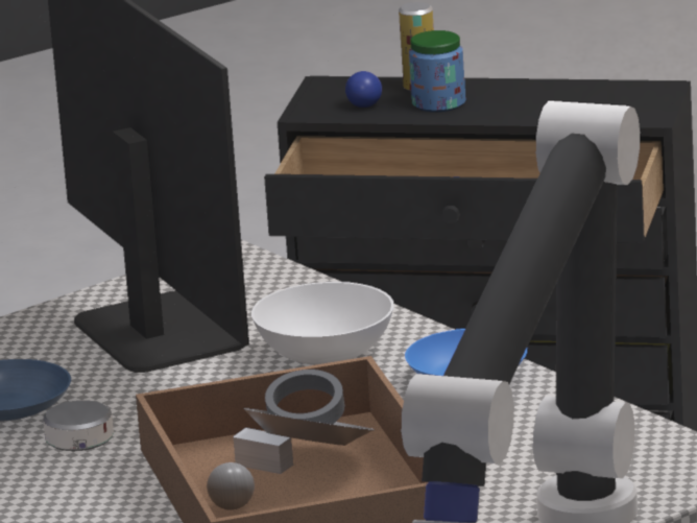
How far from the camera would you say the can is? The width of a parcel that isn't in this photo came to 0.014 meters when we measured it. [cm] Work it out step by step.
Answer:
Real size: about 8.4 cm
Edges: (44, 429), (112, 422)
Size in pixels = sqrt((112 - 44)^2 + (429 - 422)^2) = 68 px
Focal length: about 4600 px
Depth = focal length * real size / size in pixels = 4600 * 8.4 / 68 = 568.2 cm
